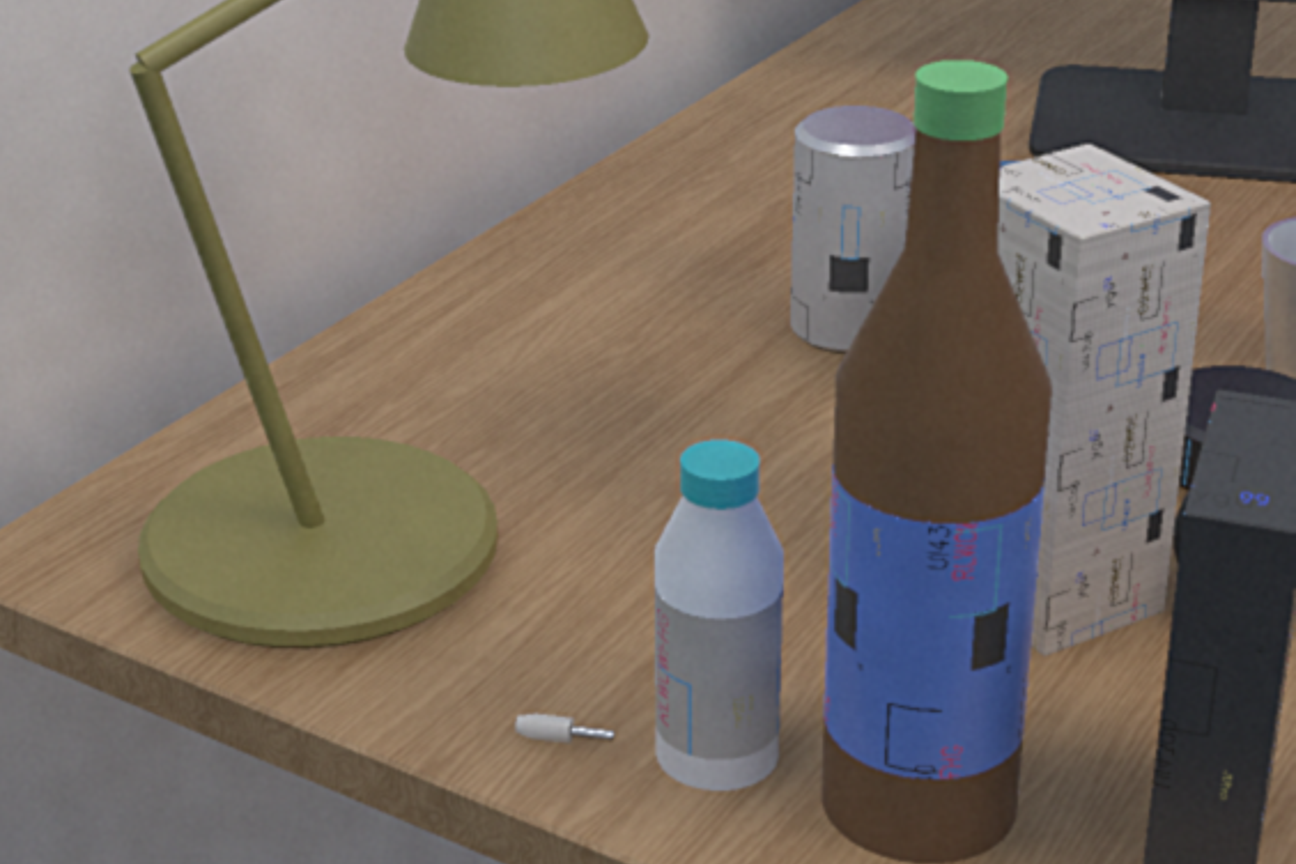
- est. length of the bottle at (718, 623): 14 cm
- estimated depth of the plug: 91 cm
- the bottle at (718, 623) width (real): 5 cm
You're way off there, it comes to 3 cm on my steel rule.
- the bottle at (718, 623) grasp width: 3 cm
